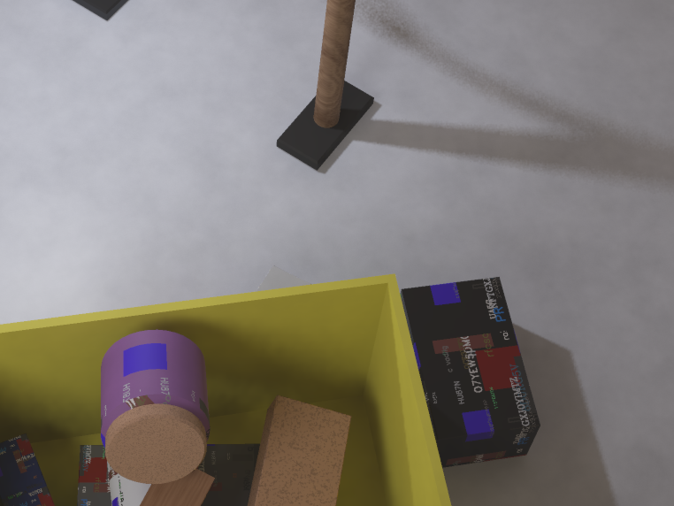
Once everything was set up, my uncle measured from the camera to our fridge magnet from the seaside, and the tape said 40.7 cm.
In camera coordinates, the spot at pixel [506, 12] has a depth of 170.3 cm.
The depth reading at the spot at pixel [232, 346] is 129.8 cm.
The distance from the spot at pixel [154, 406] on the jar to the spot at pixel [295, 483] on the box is 18.3 cm.
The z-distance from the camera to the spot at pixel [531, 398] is 137.7 cm.
